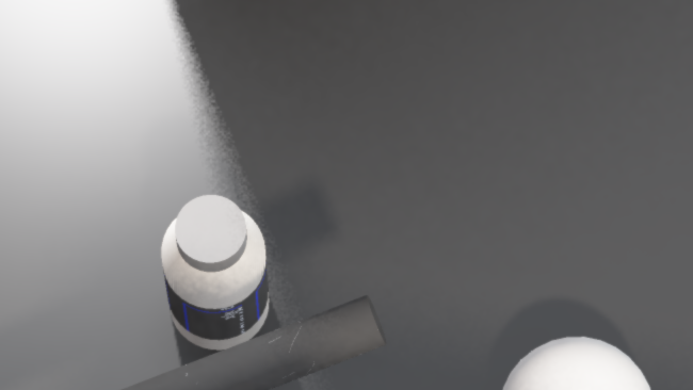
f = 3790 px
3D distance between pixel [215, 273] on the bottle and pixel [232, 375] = 0.08m
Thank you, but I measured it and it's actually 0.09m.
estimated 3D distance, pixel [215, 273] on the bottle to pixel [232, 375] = 0.09m
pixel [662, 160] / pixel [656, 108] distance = 0.03m
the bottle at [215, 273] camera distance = 1.89m
